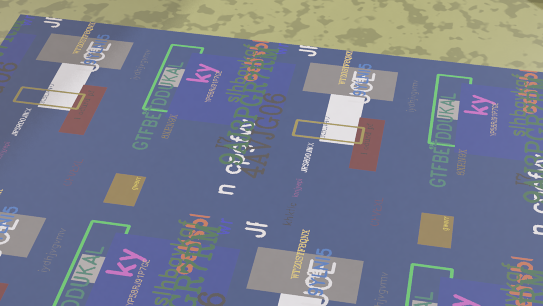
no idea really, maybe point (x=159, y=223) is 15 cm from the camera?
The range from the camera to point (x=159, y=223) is 33.4 cm.
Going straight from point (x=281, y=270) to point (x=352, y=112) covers 7.4 cm.
